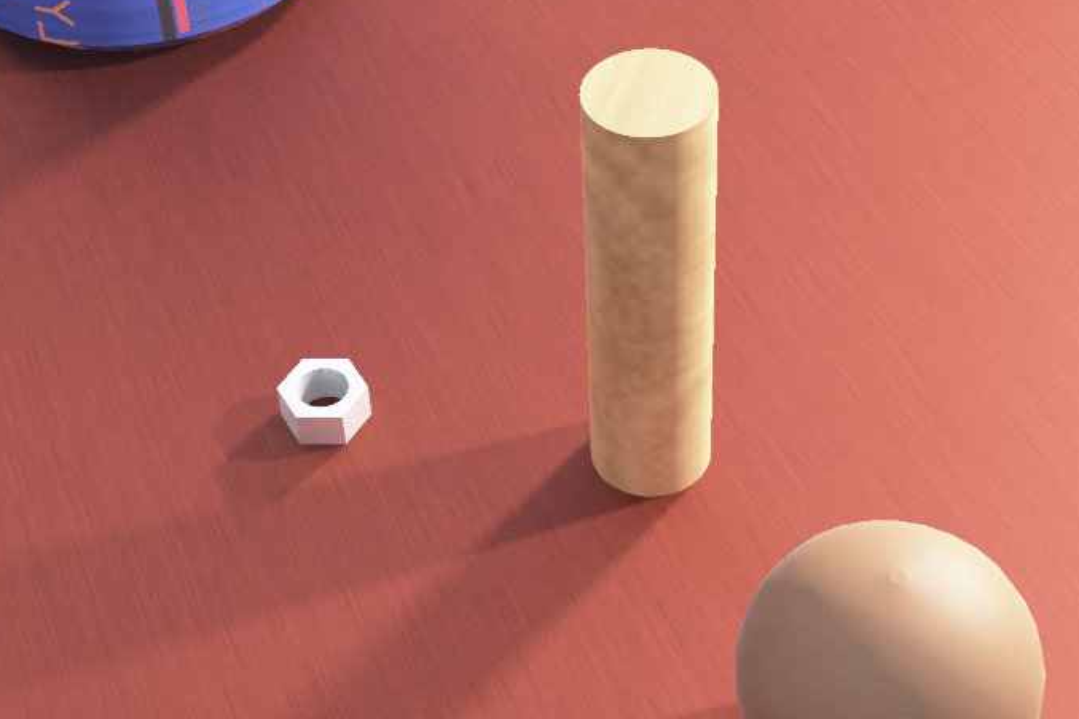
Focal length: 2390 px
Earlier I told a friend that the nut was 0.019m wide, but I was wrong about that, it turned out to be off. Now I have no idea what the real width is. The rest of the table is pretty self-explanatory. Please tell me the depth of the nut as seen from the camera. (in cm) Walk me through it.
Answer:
Actual size ≈ 1.4 cm
Edge pixels: (279, 401), (368, 401)
Apparent size = 368 − 279 = 89 px
Depth = focal length × actual size ÷ apparent size = 2390 × 1.4 ÷ 89 = 37.6 cm
